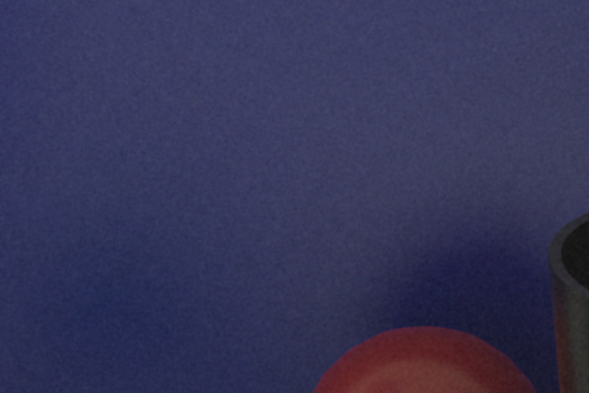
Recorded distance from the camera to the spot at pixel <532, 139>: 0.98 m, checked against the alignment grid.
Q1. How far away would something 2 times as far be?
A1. 1.96 m.

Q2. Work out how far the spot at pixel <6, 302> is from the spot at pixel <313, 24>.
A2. About 0.09 m.

